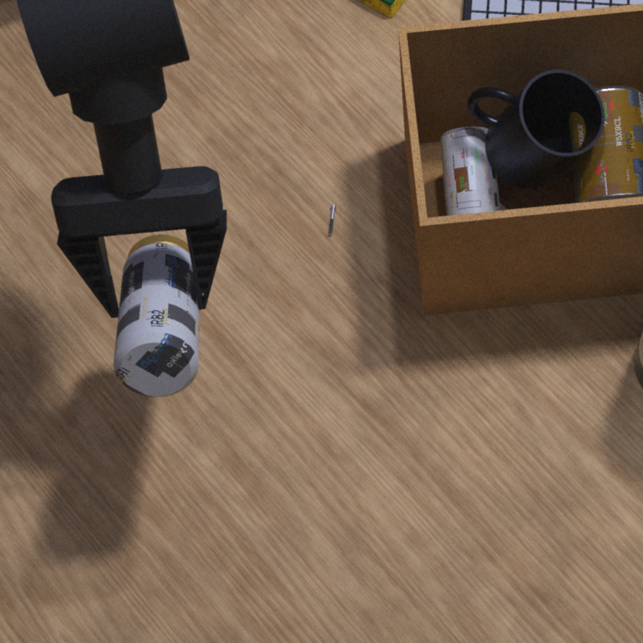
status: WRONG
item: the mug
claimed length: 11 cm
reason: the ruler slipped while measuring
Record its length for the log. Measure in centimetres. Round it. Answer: Around 13 cm
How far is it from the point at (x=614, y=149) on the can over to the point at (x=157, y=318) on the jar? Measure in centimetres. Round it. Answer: Around 46 cm
